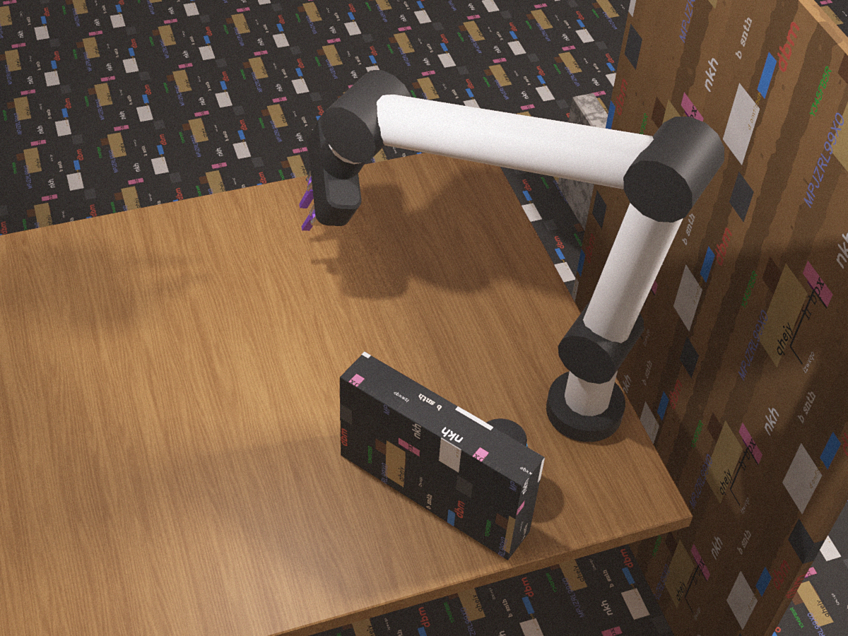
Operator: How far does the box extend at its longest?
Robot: 0.3 meters.
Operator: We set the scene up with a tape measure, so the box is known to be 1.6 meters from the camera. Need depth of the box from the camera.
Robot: 1.6 meters.
